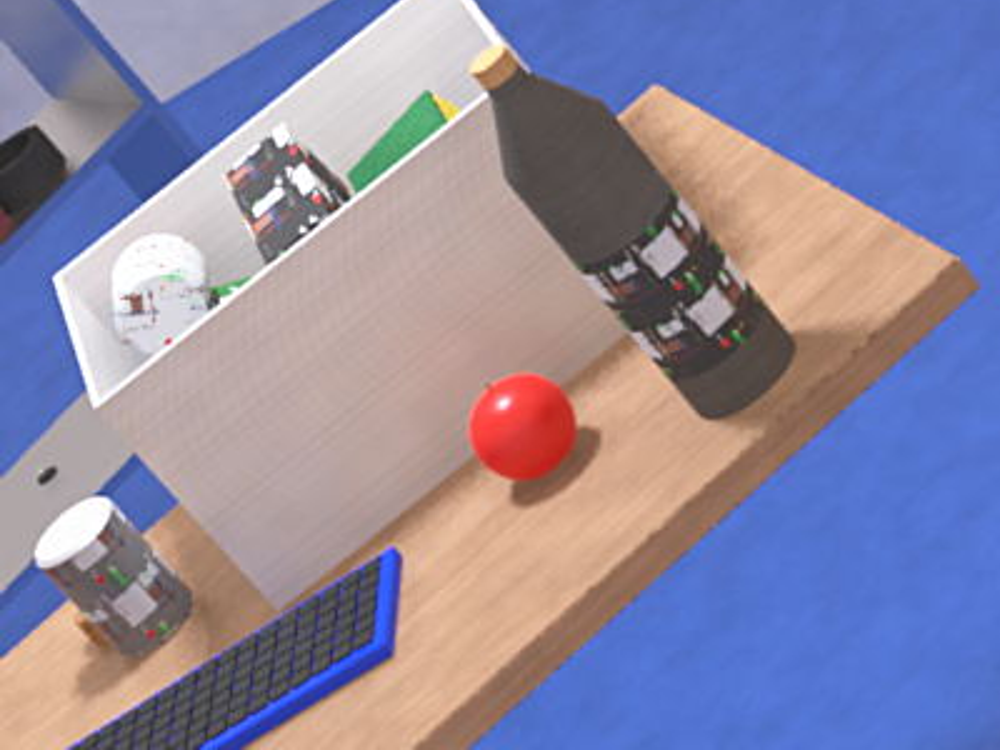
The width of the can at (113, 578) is 0.07 meters.
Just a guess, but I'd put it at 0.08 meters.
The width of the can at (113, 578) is 0.07 meters.
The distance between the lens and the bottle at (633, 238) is 2.99 meters.
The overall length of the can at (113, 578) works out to 0.12 meters.
